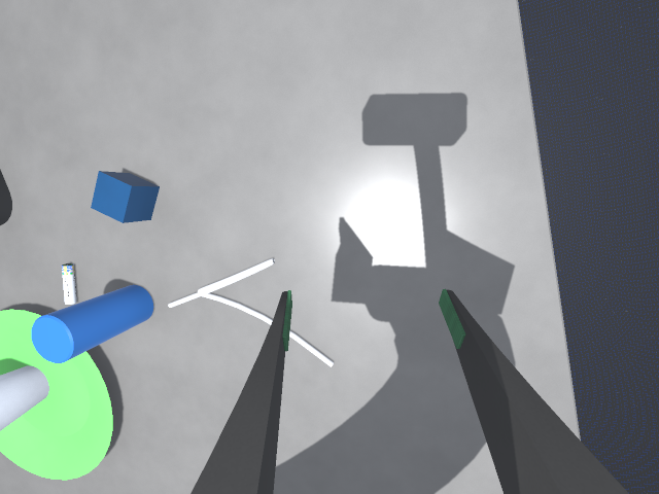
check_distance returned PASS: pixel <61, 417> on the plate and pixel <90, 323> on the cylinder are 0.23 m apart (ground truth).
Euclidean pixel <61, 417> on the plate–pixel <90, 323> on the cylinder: 0.23 m.
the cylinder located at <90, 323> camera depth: 0.276 m.
